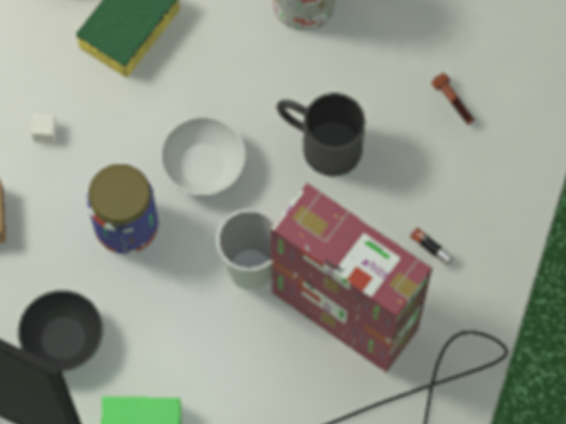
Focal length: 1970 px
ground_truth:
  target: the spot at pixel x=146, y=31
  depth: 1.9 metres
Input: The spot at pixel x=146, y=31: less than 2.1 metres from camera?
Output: yes
